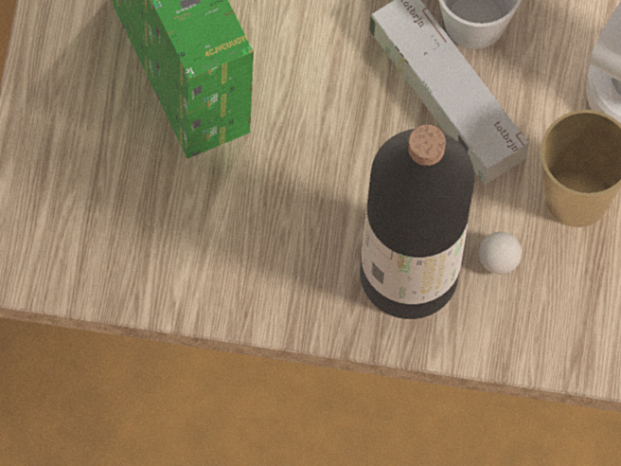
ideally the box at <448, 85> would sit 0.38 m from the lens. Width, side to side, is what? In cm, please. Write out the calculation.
Depth ≈ 419.0 cm
Opposite edges: (425, 104), (471, 69)
Apparent size = √((471 − 425)² + (104 − 69)²) = 58 px
Focal length ≈ 4680 px
Actual size = depth × apparent size ÷ focal length = 419.0 × 58 ÷ 4680 = 5.2 cm
